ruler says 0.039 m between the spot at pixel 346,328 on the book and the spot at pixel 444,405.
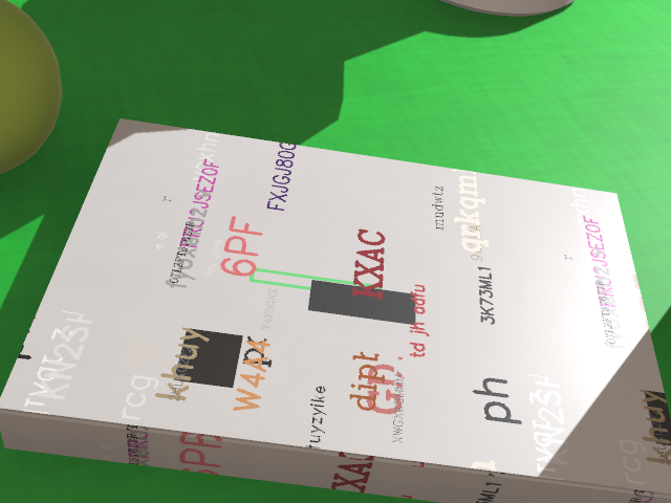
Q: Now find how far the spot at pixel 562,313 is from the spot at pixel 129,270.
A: 0.142 m.
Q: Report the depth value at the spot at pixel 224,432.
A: 0.238 m.
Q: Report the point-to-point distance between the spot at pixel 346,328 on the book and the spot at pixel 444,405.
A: 0.039 m.
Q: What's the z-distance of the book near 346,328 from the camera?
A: 0.27 m.
